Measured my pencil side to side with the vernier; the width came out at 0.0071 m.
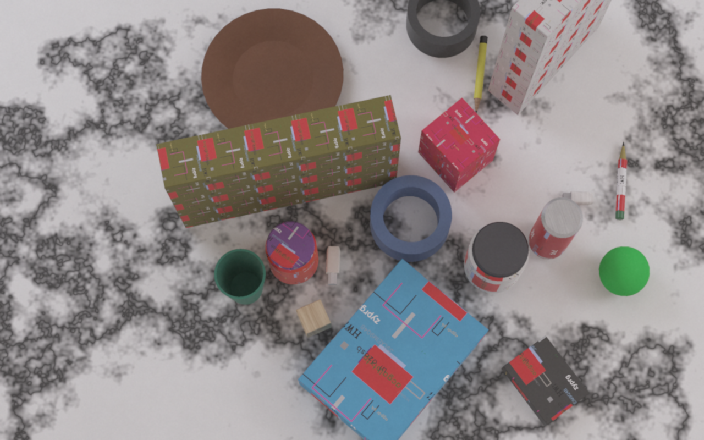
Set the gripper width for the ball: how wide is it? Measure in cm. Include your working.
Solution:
Distance ≈ 171.2 cm
Endpoints: (599, 271), (649, 271)
Apparent size = 649 - 599 = 50 px
Focal length ≈ 1300 px
Physical size = distance · apparent size / focal length = 171.2 · 50 / 1300 = 6.6 cm
